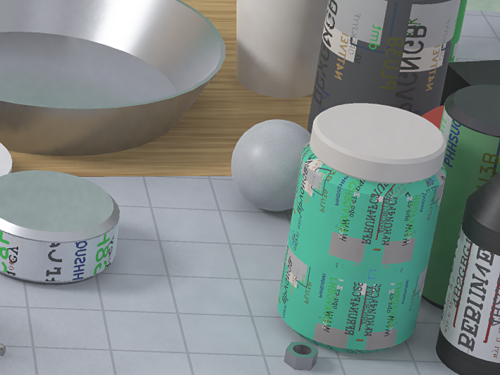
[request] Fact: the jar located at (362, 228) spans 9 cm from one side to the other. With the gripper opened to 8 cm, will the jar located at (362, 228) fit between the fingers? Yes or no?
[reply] No.
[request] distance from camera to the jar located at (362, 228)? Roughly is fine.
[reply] 137 cm.
